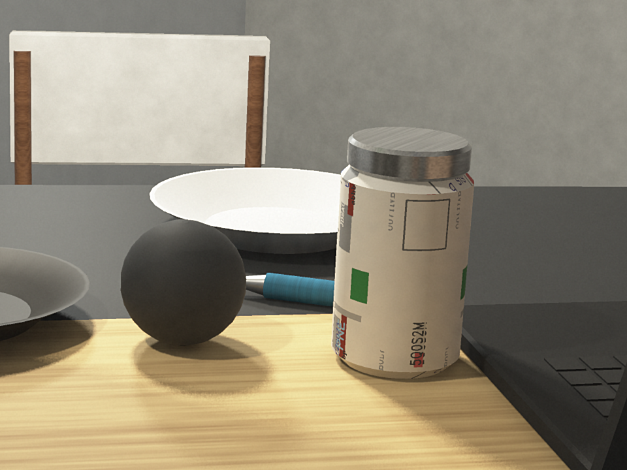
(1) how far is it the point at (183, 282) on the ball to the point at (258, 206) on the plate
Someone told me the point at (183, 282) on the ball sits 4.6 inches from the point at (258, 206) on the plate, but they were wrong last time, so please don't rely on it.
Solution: Around 12.1 inches, point to point.
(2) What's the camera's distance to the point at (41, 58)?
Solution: Around 87.9 inches.
